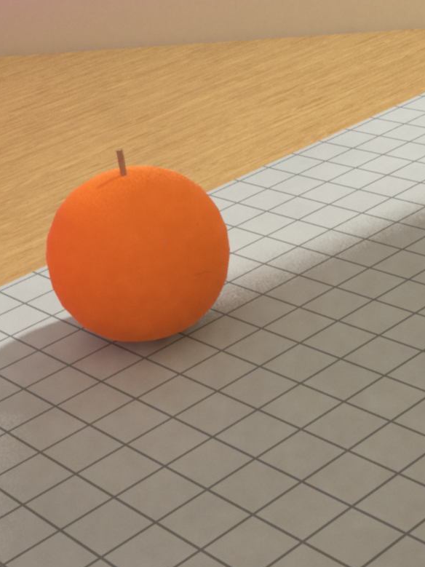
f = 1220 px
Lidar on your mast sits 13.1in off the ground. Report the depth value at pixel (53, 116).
123.4in
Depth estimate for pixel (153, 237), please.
17.2in
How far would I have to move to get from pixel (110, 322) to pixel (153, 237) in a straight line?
1.4in
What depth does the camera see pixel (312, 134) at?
107in
